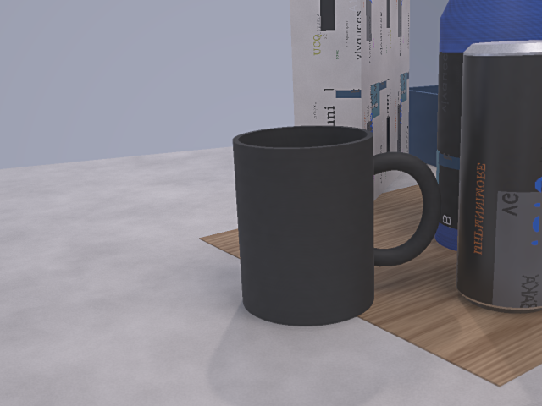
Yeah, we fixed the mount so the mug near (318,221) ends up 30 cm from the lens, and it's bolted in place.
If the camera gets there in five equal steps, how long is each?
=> 6 cm
